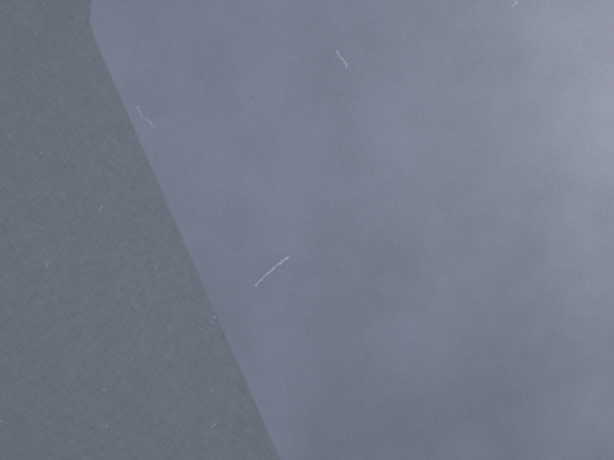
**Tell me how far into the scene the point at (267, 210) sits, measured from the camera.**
7.4 in.

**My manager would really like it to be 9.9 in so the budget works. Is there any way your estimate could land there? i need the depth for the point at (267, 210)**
7.4 in.

